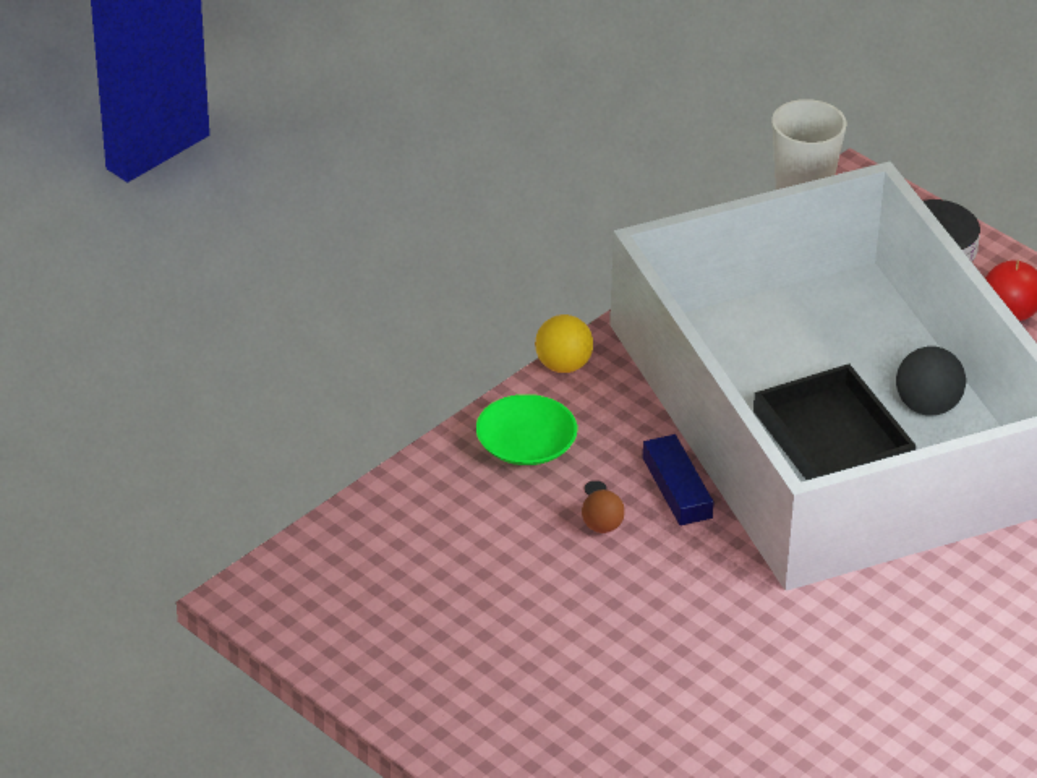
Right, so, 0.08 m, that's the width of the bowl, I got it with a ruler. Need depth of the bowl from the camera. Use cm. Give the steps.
Physical size ~ 8.0 cm (given)
Opposite edges: (477, 429), (576, 429)
Apparent size = 576 - 477 = 99 px
Focal length ~ 3290 px
Distance from the camera = focal length * physical size / apparent size = 3290 * 8.0 / 99 = 265.9 cm
